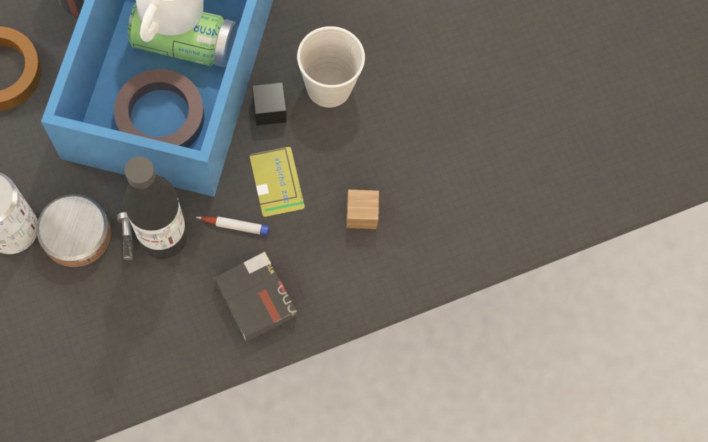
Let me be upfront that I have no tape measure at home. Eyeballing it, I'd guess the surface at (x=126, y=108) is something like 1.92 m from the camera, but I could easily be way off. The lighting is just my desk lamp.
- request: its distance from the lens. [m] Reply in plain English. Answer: Close to 1.43 m.
